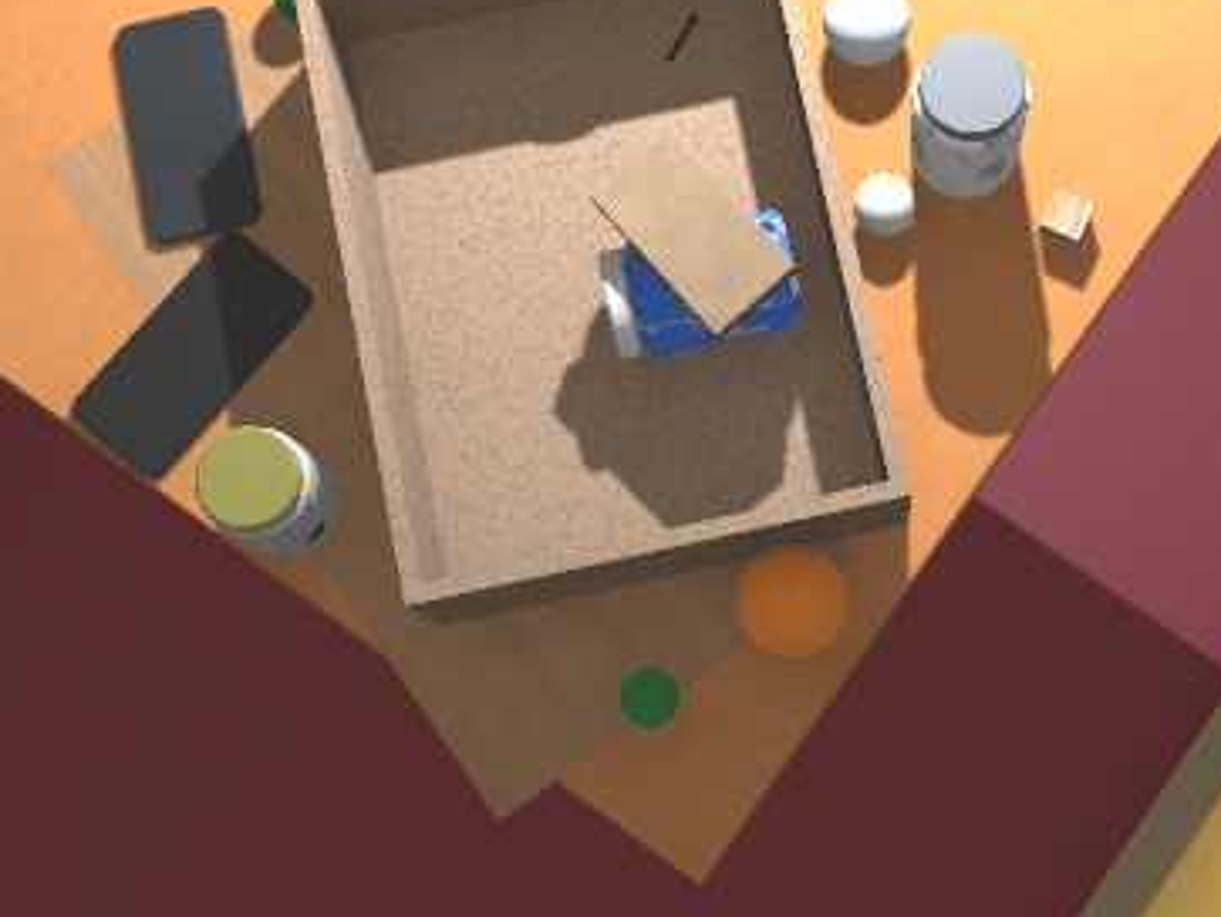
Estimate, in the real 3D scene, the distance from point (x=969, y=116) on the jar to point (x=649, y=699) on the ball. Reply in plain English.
Straight-line distance, point (x=969, y=116) on the jar to point (x=649, y=699) on the ball: 0.4 metres.
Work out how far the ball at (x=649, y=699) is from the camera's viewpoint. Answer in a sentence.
Along the camera's viewing axis, the ball at (x=649, y=699) is 1.5 metres out.
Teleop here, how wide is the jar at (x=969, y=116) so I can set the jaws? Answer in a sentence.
The jar at (x=969, y=116) measures 0.07 metres across.
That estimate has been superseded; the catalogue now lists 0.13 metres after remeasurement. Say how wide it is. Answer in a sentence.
The span of the jar at (x=969, y=116) from edge to edge is 0.13 metres.
